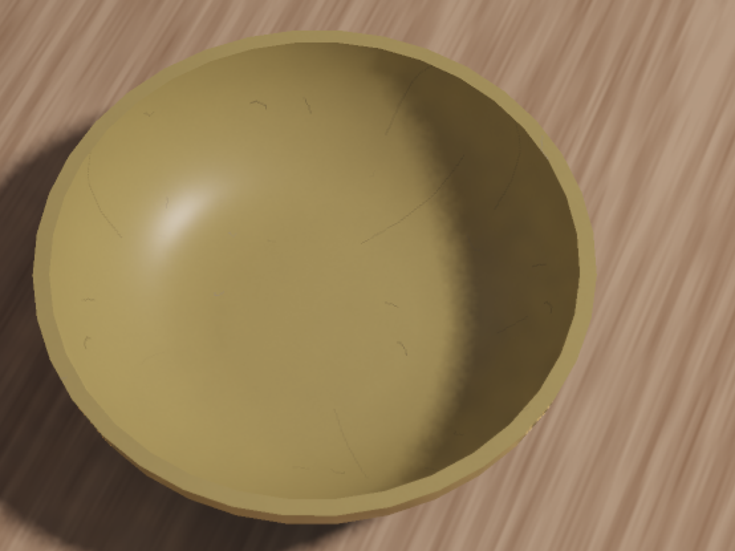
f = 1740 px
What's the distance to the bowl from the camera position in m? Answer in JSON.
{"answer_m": 0.34}
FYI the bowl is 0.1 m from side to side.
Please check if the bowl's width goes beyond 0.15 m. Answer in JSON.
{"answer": false}
